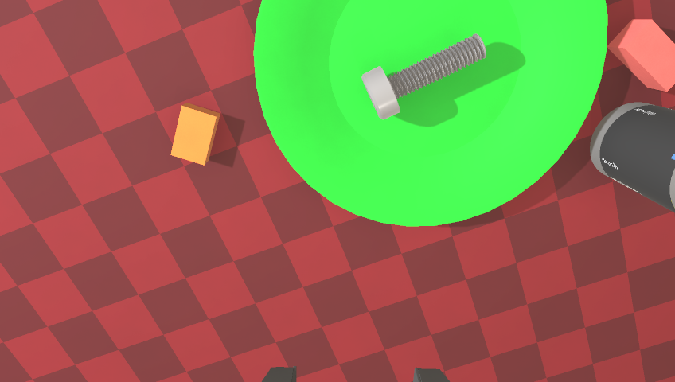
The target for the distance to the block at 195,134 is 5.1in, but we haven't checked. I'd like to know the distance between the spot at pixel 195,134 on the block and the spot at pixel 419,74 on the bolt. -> 7.1in.
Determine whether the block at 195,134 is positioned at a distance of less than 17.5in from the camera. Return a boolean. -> True
